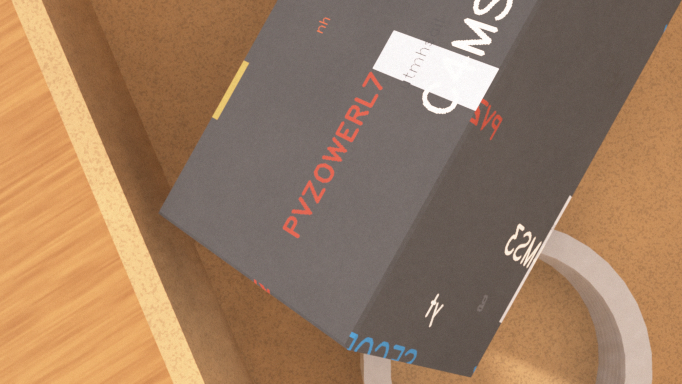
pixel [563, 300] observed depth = 267 mm
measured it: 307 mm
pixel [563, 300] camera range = 307 mm
